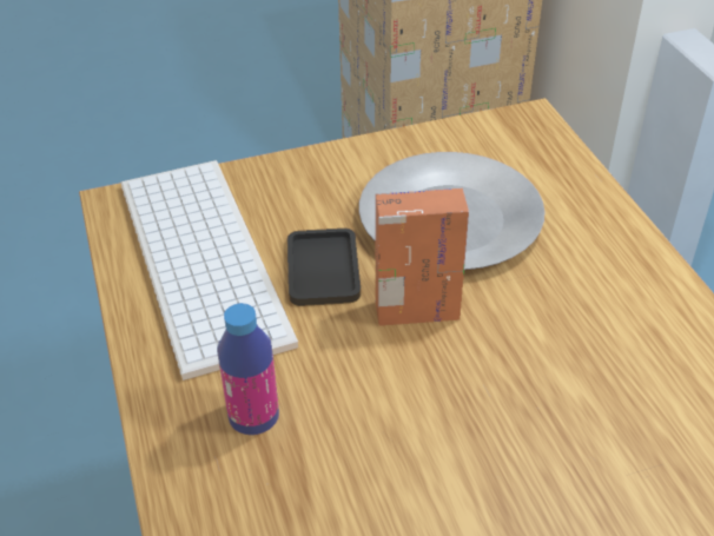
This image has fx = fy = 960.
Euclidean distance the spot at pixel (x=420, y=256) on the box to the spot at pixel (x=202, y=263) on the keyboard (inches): 11.1
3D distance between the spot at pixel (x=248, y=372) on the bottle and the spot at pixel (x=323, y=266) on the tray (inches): 10.7
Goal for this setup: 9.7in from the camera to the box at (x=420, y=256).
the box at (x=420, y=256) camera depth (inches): 40
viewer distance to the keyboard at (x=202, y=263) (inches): 44.9
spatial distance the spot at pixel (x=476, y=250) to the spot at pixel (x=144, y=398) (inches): 17
